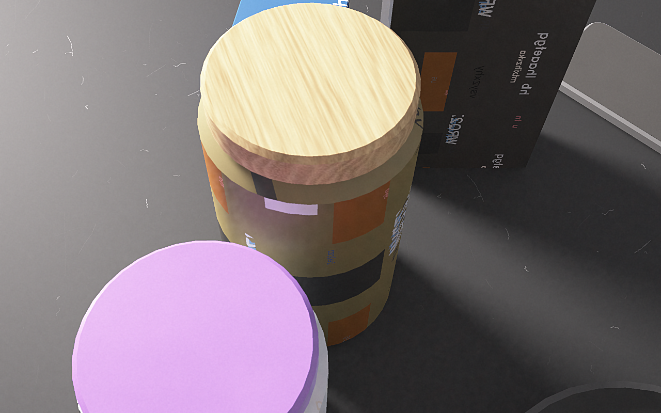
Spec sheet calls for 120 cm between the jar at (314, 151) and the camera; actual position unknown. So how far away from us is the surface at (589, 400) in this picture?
About 30.4 cm.

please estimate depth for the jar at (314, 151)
About 22.4 cm.

